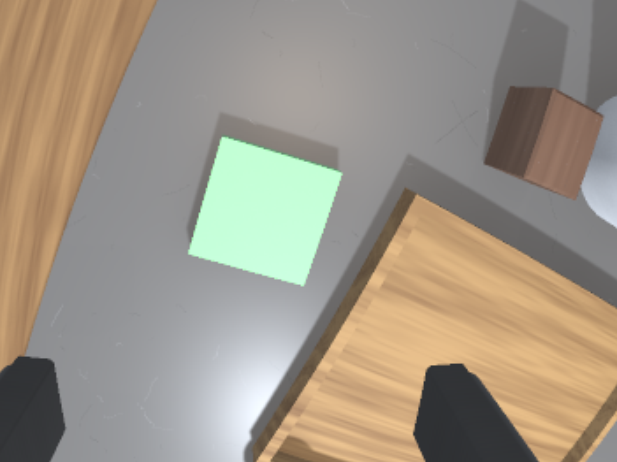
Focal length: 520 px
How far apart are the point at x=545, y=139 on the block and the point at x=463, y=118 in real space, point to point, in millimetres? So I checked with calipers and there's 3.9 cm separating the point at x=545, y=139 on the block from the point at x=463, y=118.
39 mm

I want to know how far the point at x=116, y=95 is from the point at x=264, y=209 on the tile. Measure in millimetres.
approx. 69 mm

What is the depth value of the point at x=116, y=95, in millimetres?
approx. 177 mm

